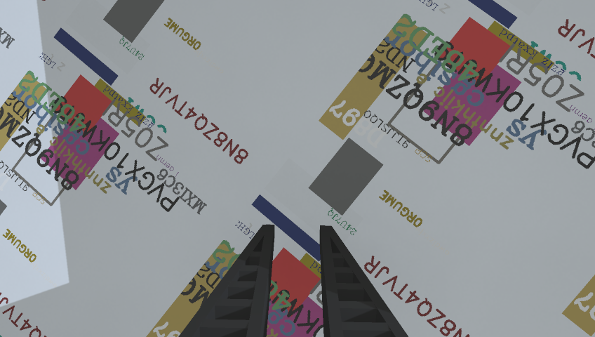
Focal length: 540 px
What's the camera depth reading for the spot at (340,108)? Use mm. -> It's about 159 mm away.
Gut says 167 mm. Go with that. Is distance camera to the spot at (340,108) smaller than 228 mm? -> Yes
